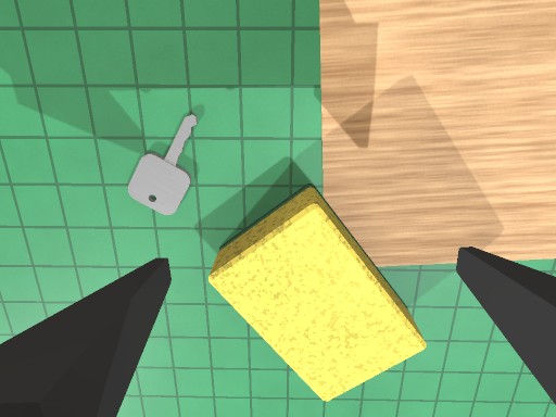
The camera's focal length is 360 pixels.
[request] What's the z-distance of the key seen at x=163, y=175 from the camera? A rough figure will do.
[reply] 18 cm
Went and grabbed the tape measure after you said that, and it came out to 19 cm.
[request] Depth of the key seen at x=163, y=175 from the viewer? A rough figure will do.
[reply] 19 cm
